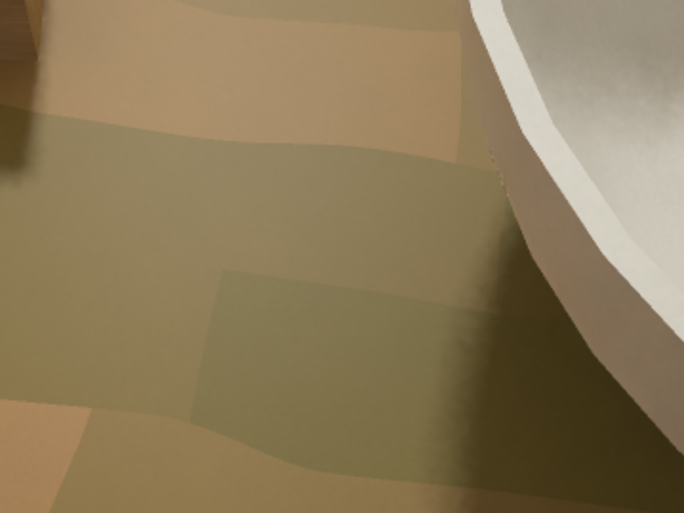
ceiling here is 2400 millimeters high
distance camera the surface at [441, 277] It's roughly 184 millimeters from the lens.
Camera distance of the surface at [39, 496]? Somewhere near 166 millimeters.
